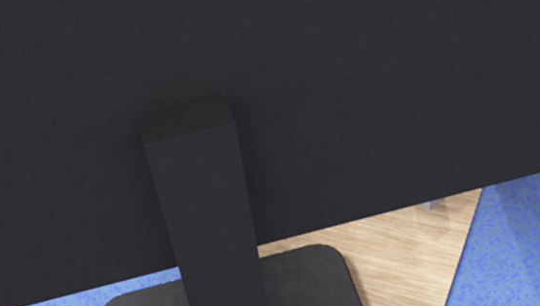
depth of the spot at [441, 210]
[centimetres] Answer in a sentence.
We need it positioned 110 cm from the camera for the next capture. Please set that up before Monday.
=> It's 83.7 cm away.
